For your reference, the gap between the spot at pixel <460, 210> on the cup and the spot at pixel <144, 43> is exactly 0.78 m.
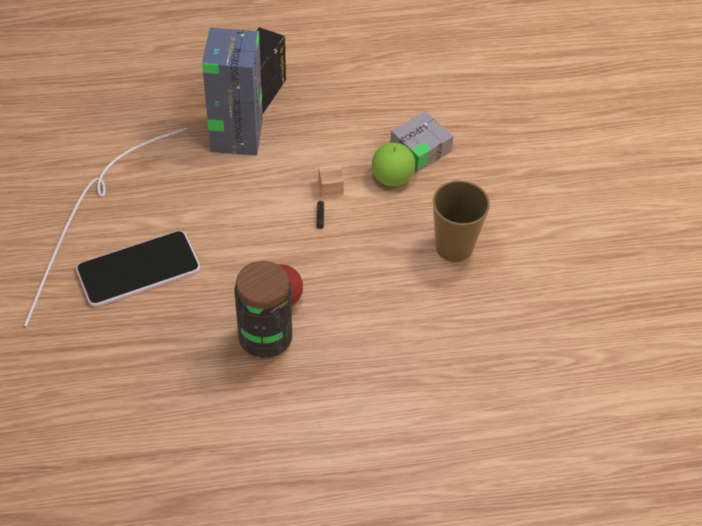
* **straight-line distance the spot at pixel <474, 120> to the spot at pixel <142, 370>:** 0.83 m
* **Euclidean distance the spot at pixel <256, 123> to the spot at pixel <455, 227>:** 0.44 m
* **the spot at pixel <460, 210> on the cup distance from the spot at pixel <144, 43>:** 0.78 m
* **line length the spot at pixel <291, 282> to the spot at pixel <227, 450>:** 0.31 m
